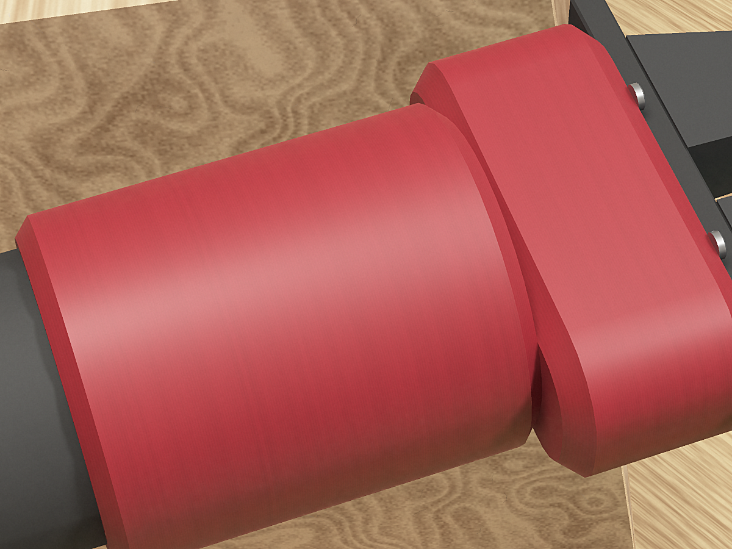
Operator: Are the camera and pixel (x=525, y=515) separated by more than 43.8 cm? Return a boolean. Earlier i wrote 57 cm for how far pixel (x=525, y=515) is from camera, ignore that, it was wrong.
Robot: True
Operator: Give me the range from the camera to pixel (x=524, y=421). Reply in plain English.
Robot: 36.1 cm.
